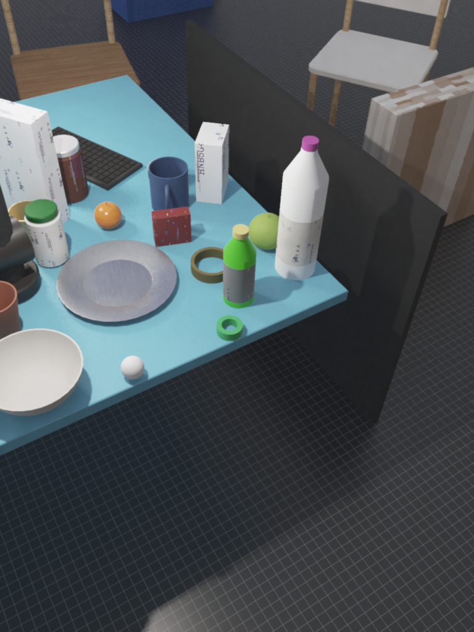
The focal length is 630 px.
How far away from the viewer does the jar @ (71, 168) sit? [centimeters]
It's roughly 143 cm from the lens.
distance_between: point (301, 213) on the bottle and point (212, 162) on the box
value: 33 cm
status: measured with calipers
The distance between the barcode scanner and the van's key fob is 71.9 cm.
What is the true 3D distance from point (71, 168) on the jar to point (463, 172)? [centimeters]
156 cm
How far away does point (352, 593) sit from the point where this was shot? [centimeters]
That's 156 cm.
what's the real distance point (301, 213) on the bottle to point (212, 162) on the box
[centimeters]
The stated value is 33 cm.
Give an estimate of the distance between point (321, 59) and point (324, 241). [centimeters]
It comes to 115 cm.
